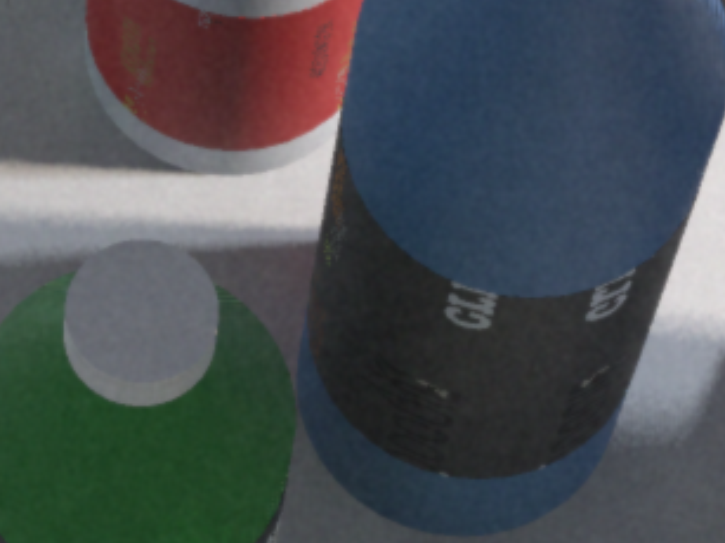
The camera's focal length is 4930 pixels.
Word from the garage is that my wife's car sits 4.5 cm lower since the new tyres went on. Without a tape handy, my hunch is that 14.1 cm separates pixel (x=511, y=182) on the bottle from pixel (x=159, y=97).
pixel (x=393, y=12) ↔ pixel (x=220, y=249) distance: 20.5 cm
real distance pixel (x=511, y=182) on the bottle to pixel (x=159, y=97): 19.6 cm
